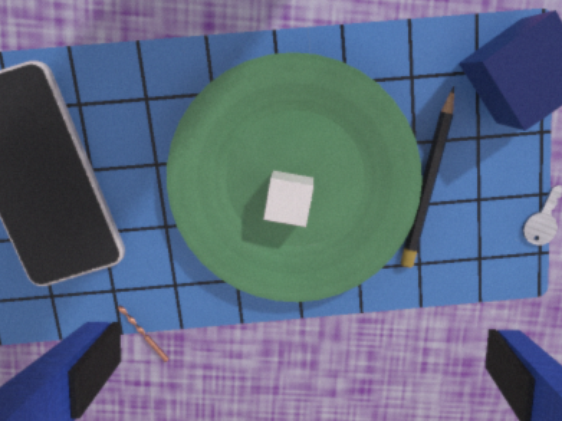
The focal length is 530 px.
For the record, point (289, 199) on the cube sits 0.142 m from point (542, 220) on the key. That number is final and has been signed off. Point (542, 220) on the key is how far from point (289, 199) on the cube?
0.142 m

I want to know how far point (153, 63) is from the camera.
0.272 m

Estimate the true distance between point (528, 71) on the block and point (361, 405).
0.212 m

